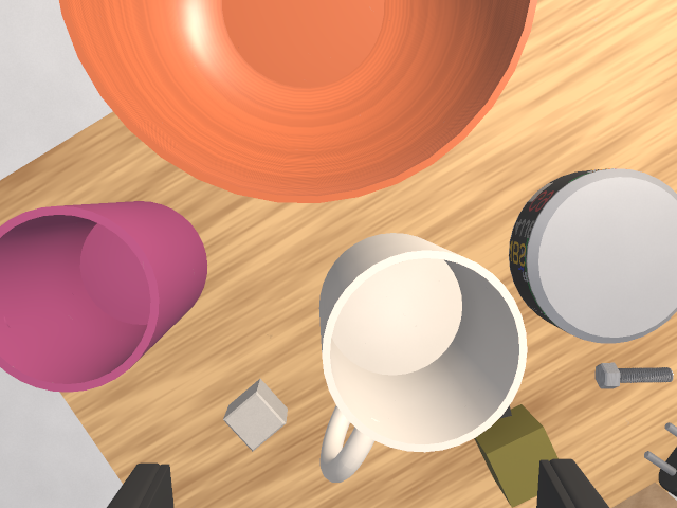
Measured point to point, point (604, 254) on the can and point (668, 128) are 8.7 cm apart.
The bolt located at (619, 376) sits 31.3 cm from the camera.
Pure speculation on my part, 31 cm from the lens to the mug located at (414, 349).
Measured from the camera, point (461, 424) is 23.8 cm away.
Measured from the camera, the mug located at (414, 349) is 31.5 cm away.
